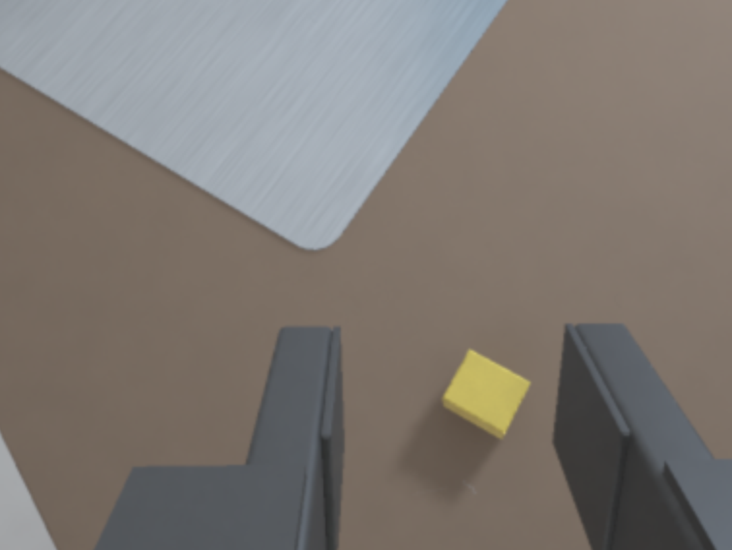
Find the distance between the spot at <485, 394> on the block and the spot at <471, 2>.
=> approx. 20.6 centimeters
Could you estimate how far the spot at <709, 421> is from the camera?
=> approx. 26.6 centimeters
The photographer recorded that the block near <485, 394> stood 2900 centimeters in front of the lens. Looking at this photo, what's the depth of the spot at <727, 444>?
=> approx. 26.3 centimeters
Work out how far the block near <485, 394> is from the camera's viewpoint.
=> That 2900 centimeters doesn't fit this picture. I'd estimate 26.3 centimeters.
